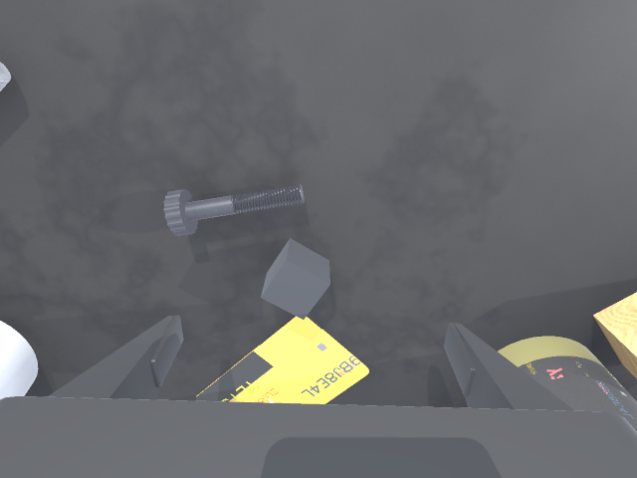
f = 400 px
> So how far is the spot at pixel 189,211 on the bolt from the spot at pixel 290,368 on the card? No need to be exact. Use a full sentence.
The Euclidean distance from the spot at pixel 189,211 on the bolt to the spot at pixel 290,368 on the card measures 10 centimeters.
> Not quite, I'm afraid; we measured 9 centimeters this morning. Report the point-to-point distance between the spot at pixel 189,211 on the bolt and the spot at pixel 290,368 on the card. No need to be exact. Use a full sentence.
The direct distance between the spot at pixel 189,211 on the bolt and the spot at pixel 290,368 on the card works out to 9 centimeters.
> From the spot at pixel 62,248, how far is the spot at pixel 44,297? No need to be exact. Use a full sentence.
In the real scene, the spot at pixel 62,248 and the spot at pixel 44,297 are separated by 3 centimeters, point to point.
